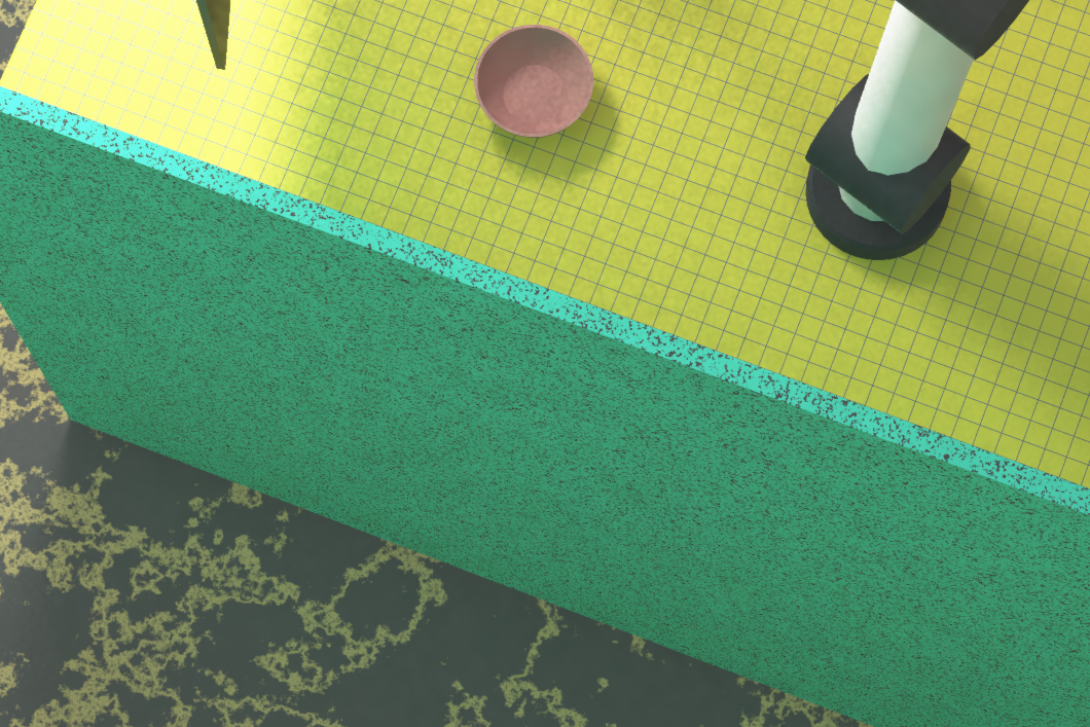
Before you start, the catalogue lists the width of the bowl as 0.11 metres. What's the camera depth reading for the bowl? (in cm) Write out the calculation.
Actual size = 11.0 cm, as given
Opposite edges: (474, 81), (592, 81)
Size in the image = 592 - 474 = 118 px
Focal length ~ 3250 px
Distance from the camera = focal length * actual size / size in the image = 3250 * 11.0 / 118 = 303.0 cm
